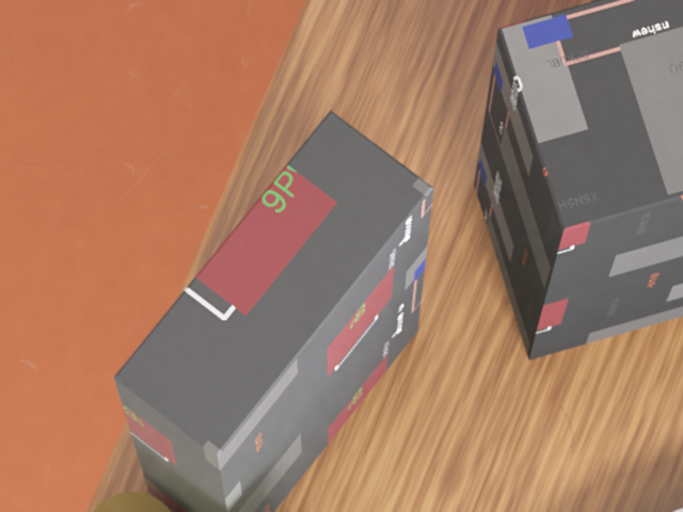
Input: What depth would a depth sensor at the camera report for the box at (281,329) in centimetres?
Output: 95 cm.
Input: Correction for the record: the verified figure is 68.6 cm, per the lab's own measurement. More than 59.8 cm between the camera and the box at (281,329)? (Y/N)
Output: Y.
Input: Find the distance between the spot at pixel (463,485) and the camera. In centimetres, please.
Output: 81.7 cm.
